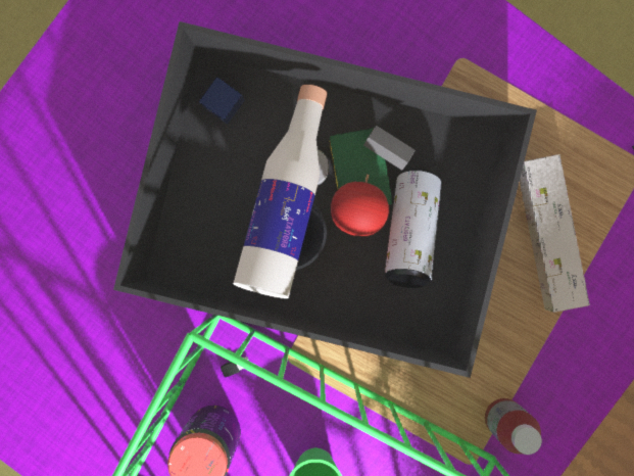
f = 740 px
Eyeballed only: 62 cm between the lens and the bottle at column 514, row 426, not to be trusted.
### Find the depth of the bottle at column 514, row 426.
83.7 cm.

